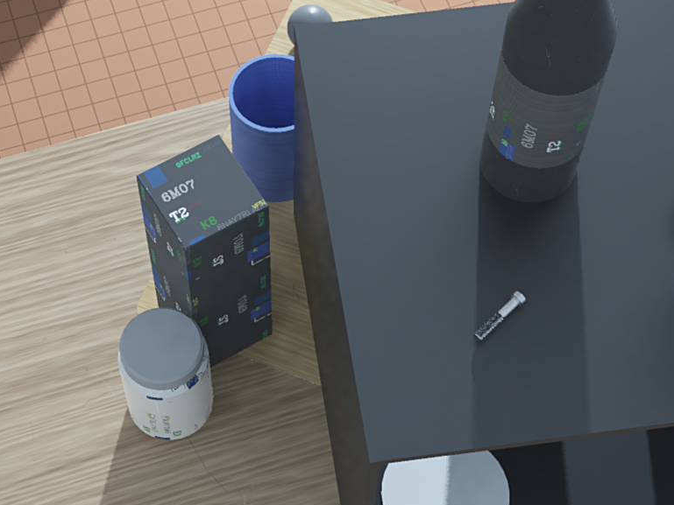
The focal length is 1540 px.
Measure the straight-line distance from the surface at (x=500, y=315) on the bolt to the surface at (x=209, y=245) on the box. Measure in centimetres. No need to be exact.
21 centimetres
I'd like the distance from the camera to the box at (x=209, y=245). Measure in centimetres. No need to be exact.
100 centimetres
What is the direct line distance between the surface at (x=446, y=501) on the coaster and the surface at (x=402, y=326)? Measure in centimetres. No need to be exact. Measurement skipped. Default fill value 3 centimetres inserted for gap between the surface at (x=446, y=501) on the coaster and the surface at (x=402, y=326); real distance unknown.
24 centimetres
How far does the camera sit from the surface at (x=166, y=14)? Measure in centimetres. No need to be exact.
218 centimetres
